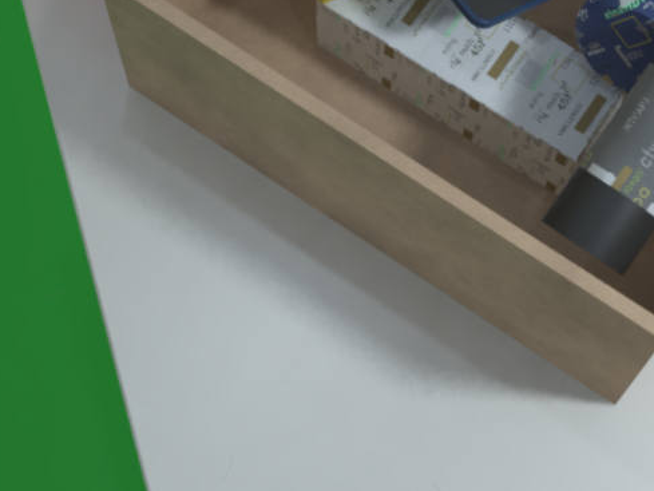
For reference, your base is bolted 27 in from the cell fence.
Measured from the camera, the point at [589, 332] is 40.1 in away.
